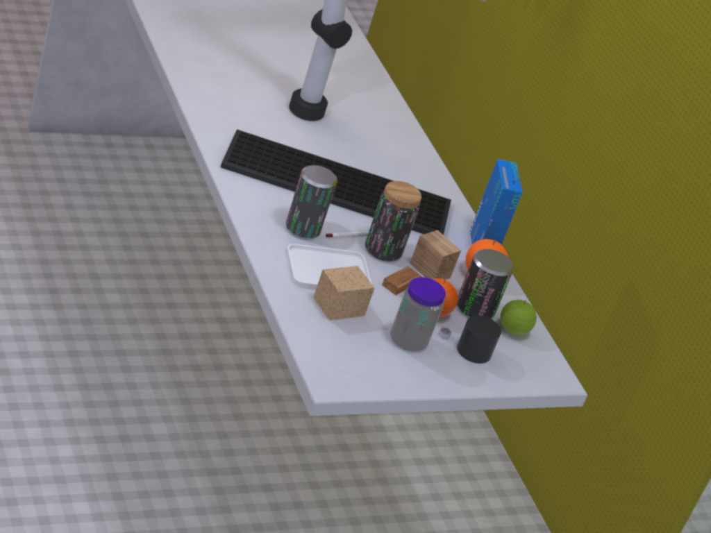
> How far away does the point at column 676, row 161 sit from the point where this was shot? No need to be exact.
3.3 meters
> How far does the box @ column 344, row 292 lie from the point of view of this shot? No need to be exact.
2.9 meters
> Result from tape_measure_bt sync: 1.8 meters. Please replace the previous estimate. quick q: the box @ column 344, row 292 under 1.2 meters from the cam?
No
